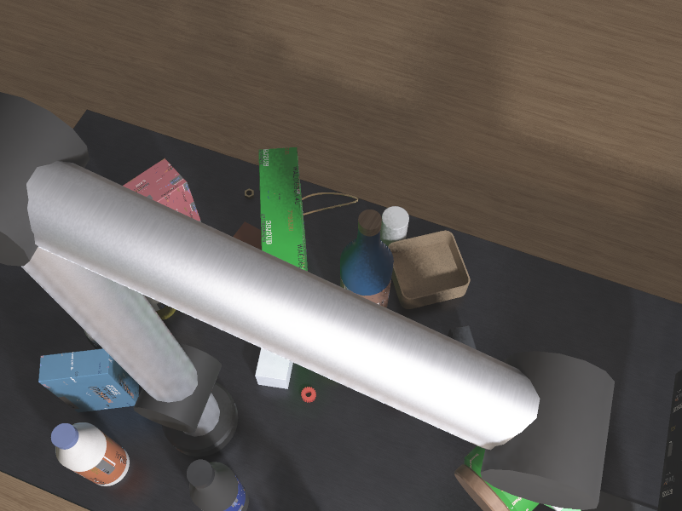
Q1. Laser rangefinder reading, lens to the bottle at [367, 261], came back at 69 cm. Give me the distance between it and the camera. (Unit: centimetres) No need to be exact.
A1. 69 cm

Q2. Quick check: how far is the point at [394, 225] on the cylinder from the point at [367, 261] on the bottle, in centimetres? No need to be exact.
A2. Roughly 16 cm

